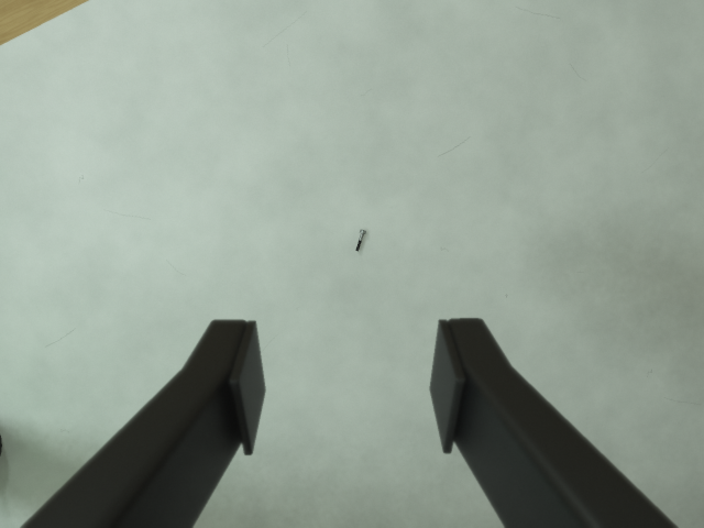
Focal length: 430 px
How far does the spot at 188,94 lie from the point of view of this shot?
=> 13.9in
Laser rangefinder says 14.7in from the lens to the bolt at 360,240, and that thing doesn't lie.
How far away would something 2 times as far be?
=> 29.4in
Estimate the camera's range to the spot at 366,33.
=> 13.9in
